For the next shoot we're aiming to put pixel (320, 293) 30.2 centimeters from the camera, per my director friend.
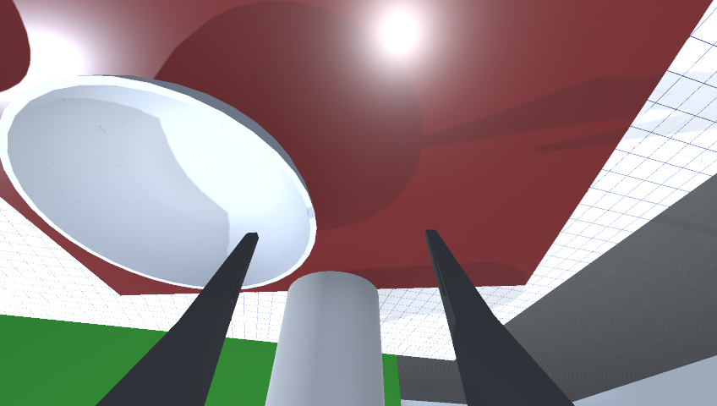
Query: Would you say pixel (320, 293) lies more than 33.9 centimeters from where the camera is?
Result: No.
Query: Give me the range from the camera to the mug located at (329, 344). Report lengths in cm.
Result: Around 20.1 centimeters.
